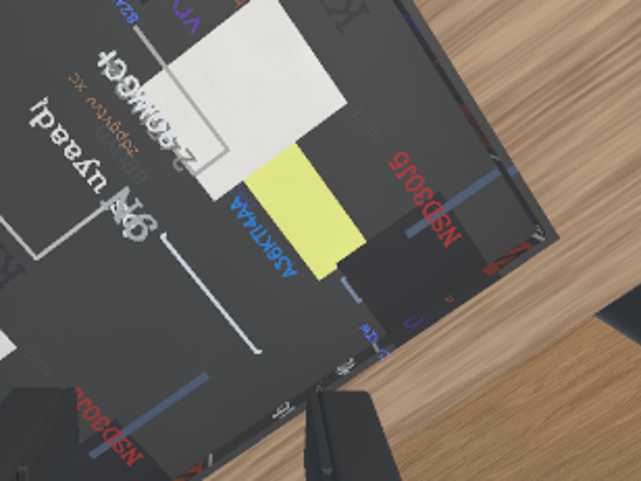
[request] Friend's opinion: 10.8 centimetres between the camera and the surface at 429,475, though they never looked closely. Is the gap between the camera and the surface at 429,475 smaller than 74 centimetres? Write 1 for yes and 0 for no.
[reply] 0
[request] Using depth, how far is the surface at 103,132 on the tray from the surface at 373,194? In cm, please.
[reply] ~10.4 centimetres
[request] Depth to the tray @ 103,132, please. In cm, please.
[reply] ~19.5 centimetres
